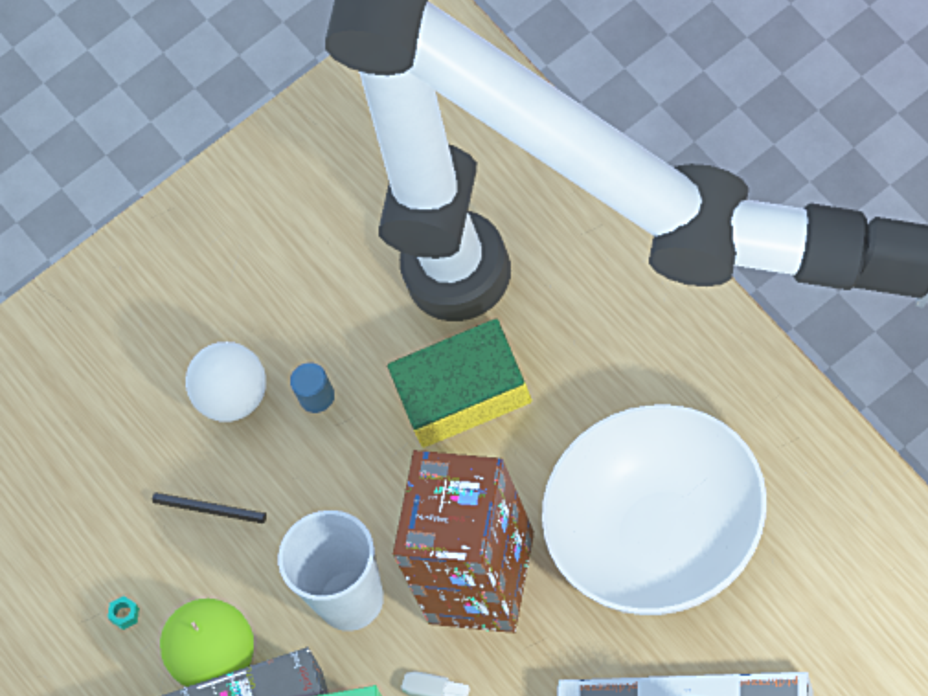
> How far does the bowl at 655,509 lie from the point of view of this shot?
around 3.04 m
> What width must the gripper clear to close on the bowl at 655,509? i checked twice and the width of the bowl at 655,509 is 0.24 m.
0.24 m
